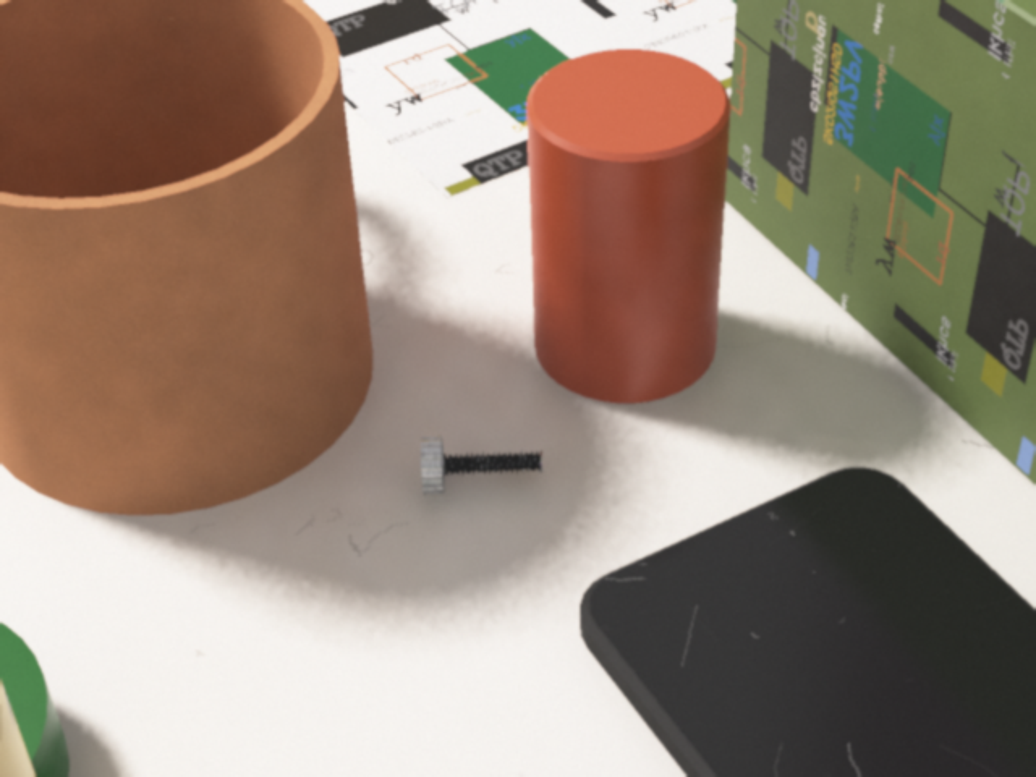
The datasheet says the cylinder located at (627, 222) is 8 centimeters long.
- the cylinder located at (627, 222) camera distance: 37 centimeters
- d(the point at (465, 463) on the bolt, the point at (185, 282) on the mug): 8 centimeters
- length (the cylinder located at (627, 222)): 8 centimeters
